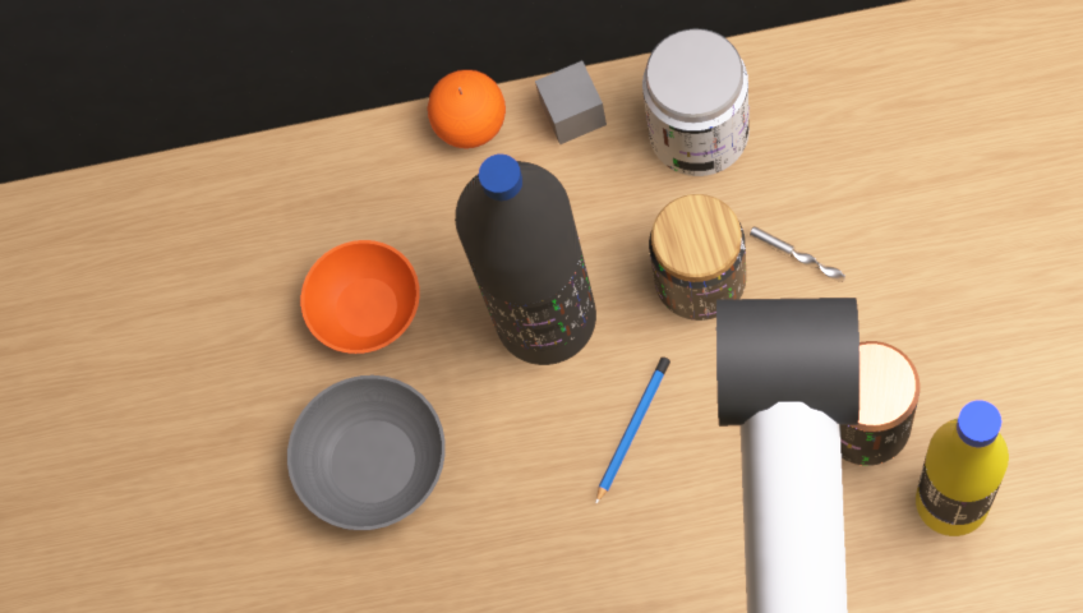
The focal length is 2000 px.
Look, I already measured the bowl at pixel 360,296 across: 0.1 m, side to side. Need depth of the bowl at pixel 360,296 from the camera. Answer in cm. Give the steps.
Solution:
Actual size = 10.0 cm (your figure)
Edges: (302, 296), (418, 296)
Size in pixels = 418 − 302 = 116 px
Distance = focal length × actual size / size in pixels = 2000 × 10.0 / 116 = 172.4 cm
